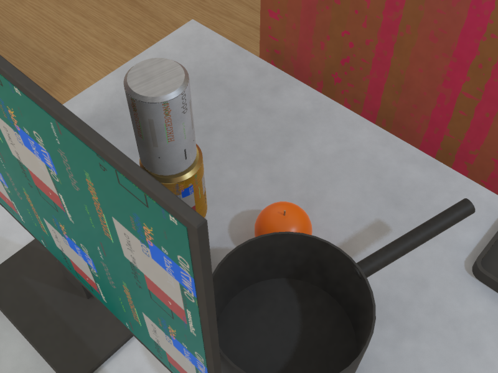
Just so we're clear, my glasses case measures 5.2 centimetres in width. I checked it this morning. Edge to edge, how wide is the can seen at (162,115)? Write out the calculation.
Distance from the camera ≈ 61.8 cm
Opposite edges: (132, 122), (192, 110)
Apparent size = sqrt((192 - 132)^2 + (122 - 110)^2) = 61 px
Focal length ≈ 590 px
True size = distance from the camera * apparent size / focal length = 61.8 * 61 / 590 = 6.4 cm
